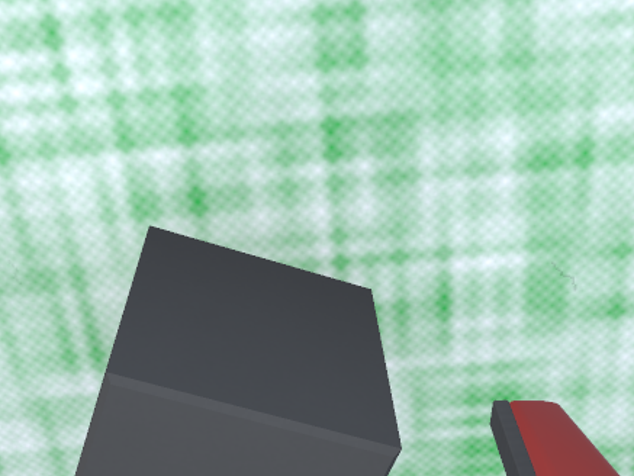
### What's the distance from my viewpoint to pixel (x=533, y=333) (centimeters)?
around 14.6 cm

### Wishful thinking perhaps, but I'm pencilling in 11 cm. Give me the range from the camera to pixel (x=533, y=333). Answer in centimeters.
around 14.6 cm

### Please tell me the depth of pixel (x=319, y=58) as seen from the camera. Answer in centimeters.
around 12 cm

